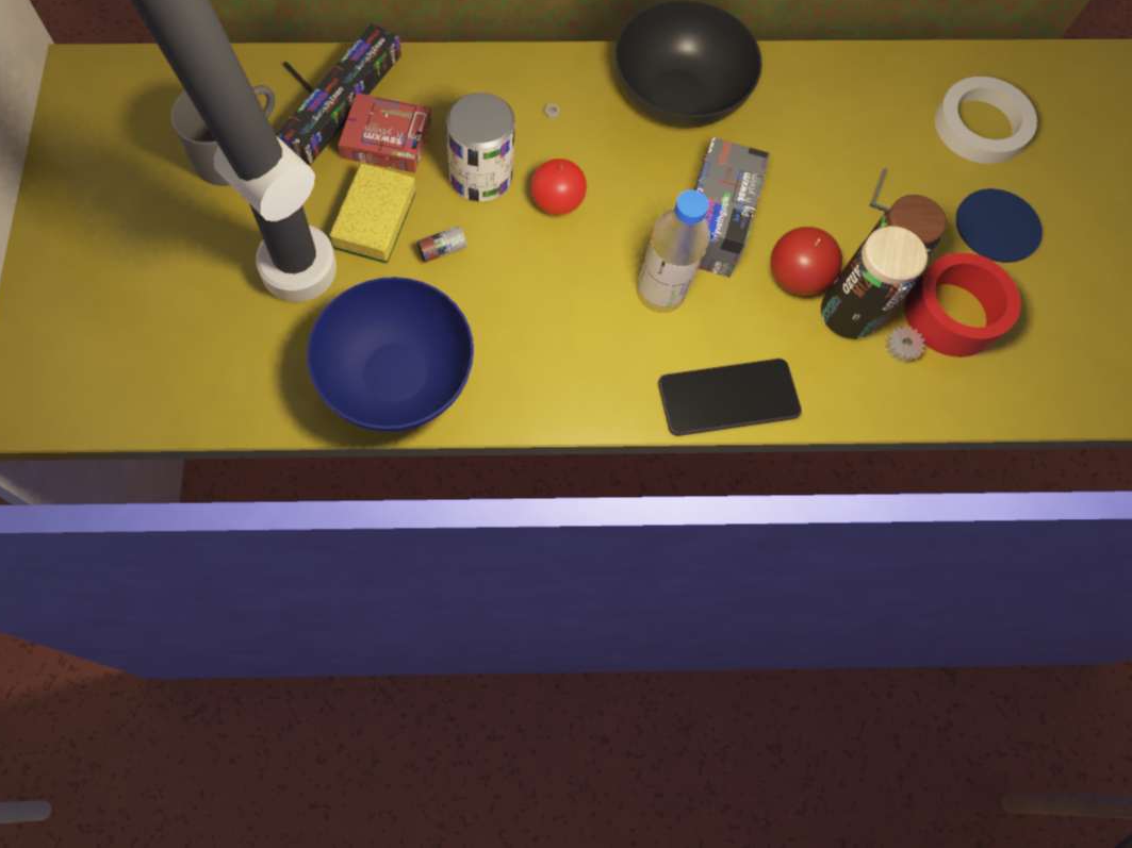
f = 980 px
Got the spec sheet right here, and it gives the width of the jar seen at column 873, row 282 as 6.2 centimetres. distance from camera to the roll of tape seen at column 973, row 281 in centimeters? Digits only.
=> 106.4
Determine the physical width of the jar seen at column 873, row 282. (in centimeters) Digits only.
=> 6.2
